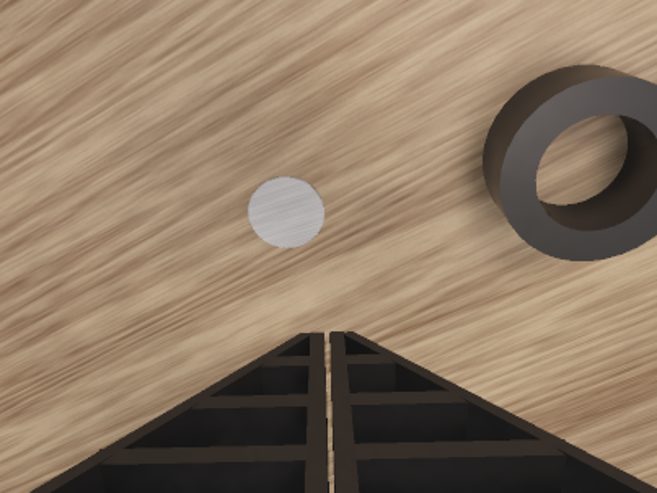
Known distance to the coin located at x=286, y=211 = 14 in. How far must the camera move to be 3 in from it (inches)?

11 in

